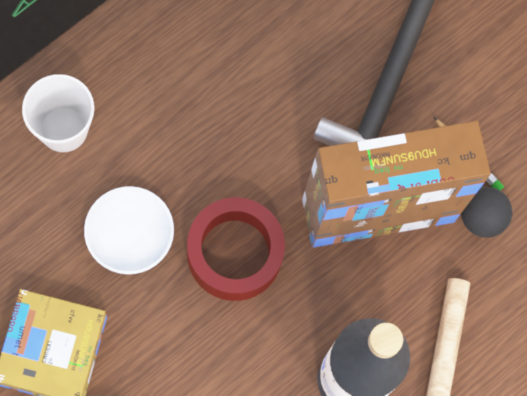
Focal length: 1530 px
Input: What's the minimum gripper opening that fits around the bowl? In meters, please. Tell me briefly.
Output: 0.1m wide.
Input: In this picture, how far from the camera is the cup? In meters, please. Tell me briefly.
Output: About 1.75m from the camera.
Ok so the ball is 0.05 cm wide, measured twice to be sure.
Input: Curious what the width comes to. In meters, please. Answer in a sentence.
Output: 0.05 cm can't be right. It looks like about 0.05m.
